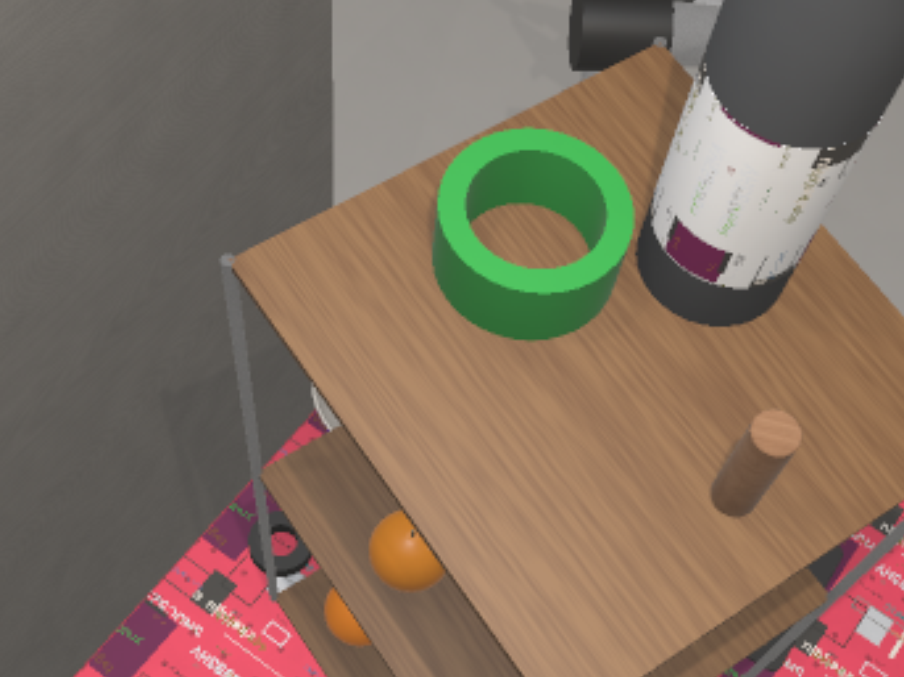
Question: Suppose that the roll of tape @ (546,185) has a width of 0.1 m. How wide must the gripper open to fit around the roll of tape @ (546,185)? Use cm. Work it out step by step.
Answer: Physical size = 10.0 cm (as stated)
No estimate is needed, so the answer is 10.0 cm.
